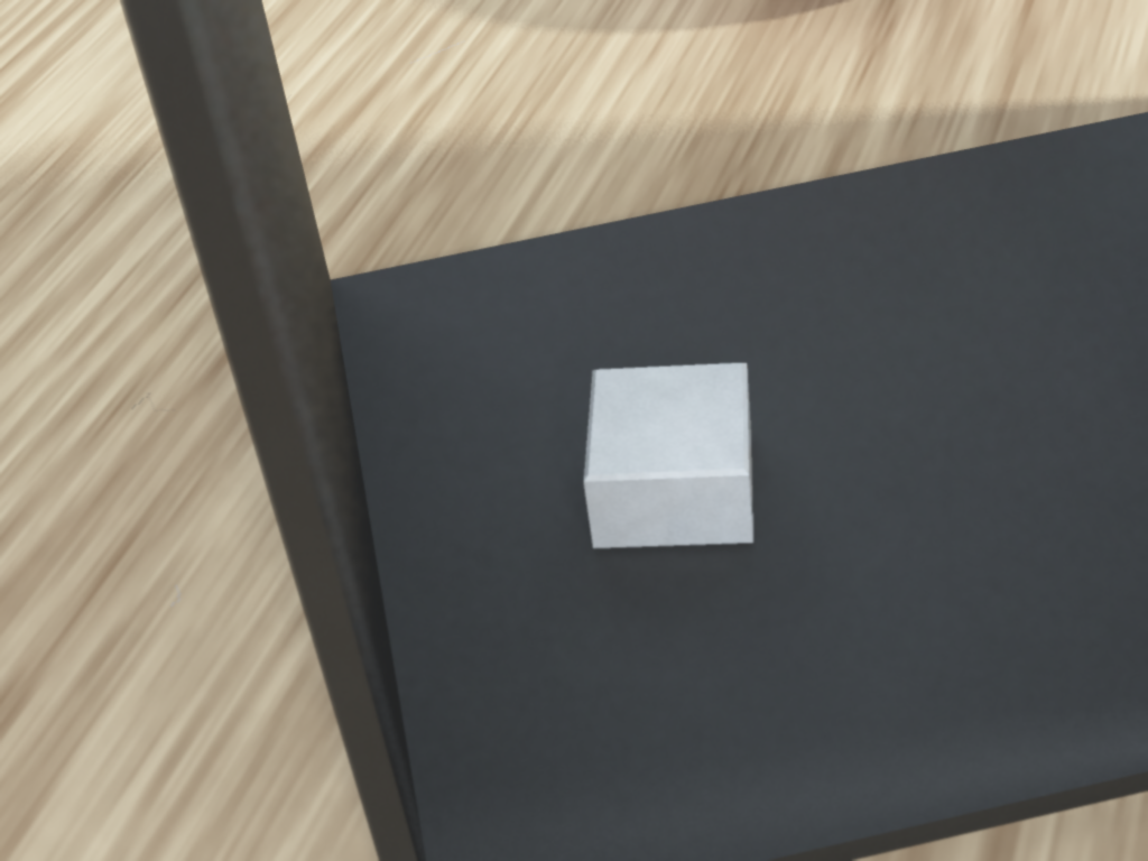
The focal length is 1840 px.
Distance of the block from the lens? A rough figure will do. About 32 cm.
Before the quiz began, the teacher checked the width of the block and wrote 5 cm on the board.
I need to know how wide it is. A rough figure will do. 5 cm.
